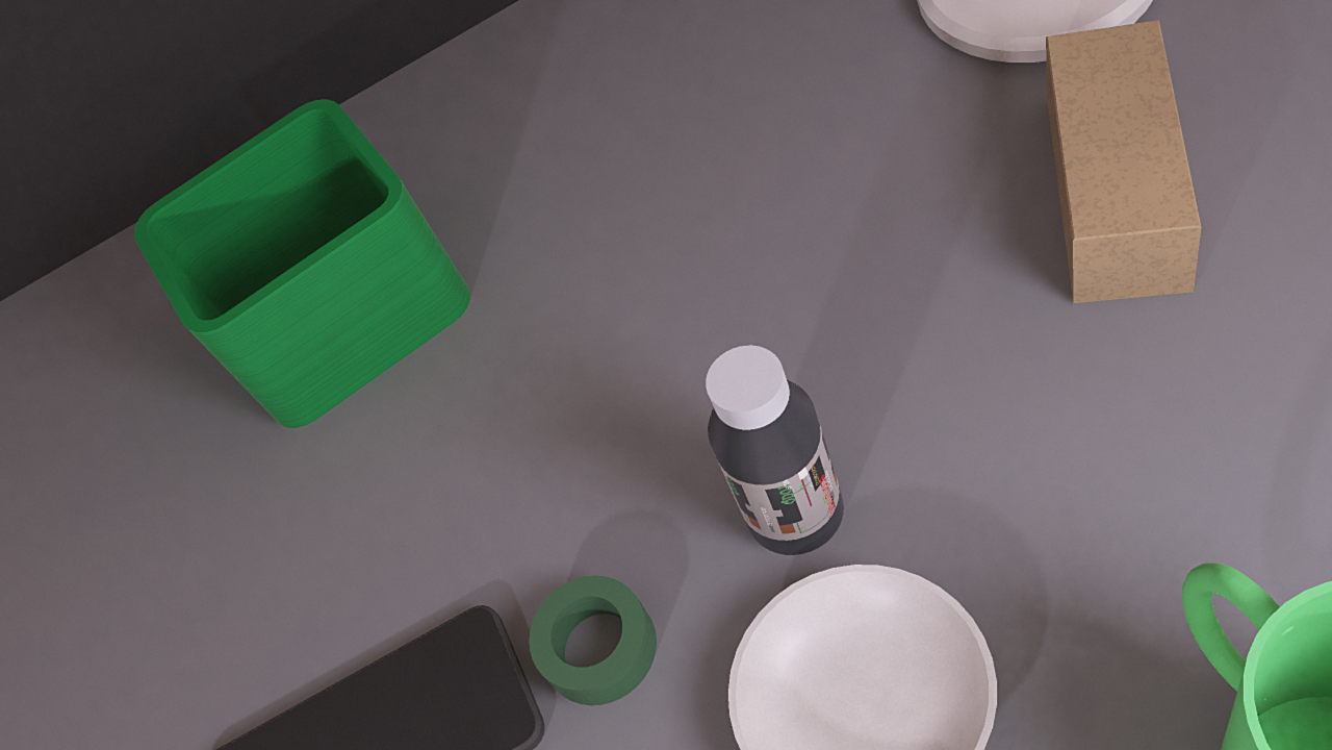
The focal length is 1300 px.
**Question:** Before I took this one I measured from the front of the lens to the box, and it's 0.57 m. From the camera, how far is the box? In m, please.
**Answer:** 0.57

